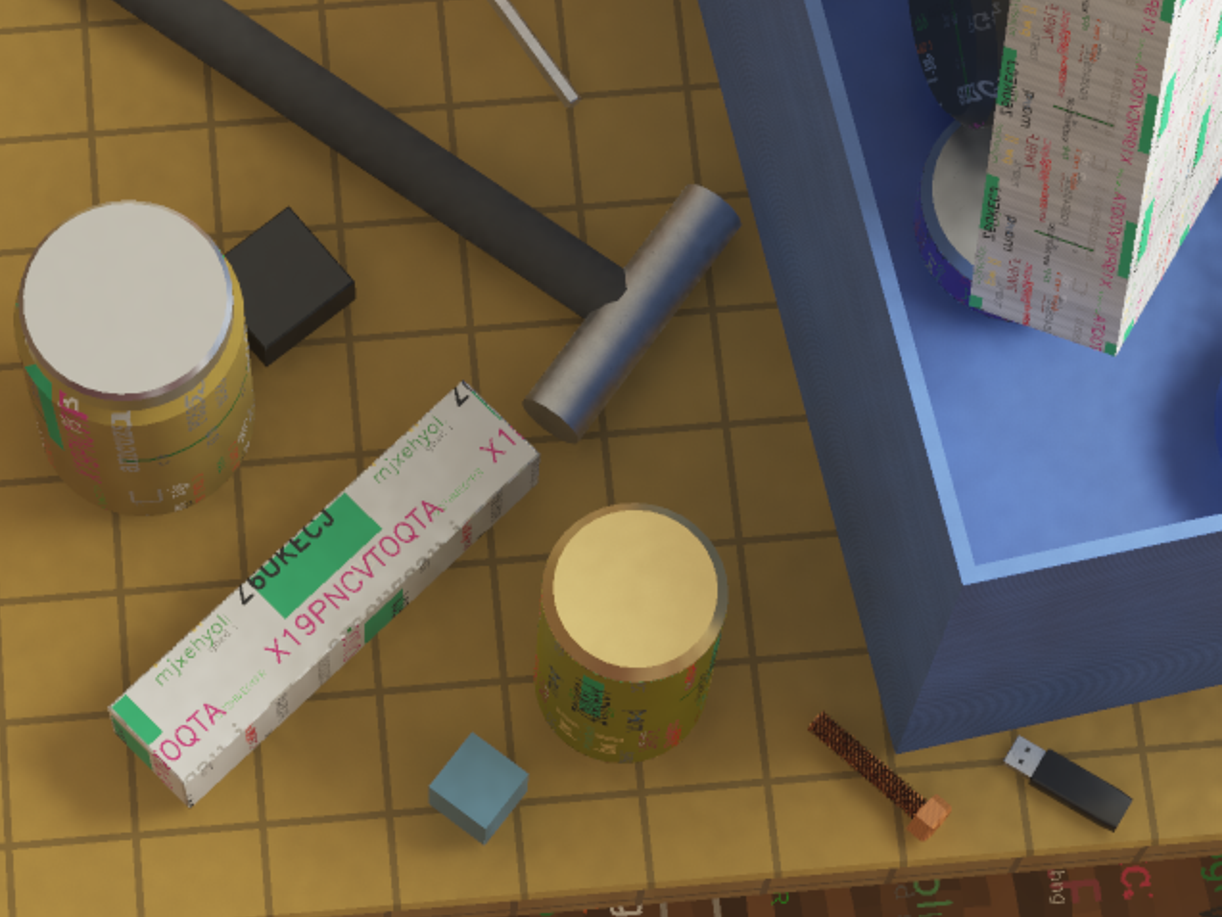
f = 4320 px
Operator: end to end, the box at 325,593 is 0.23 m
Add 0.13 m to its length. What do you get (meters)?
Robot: 0.36 m
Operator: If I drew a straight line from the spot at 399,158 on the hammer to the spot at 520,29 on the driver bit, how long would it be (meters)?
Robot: ~0.1 m
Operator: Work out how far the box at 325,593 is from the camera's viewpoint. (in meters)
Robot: ~1.98 m
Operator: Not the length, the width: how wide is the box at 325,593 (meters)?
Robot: ~0.06 m
